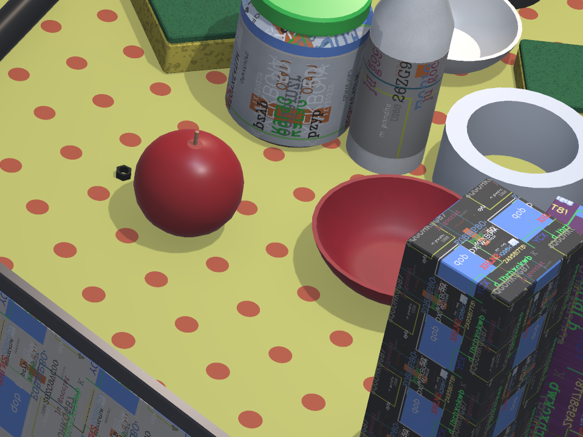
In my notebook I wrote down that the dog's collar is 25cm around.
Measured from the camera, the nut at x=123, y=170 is 169cm away.
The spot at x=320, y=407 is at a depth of 155cm.
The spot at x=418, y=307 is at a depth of 140cm.
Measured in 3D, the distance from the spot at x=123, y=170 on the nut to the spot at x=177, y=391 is 20cm.
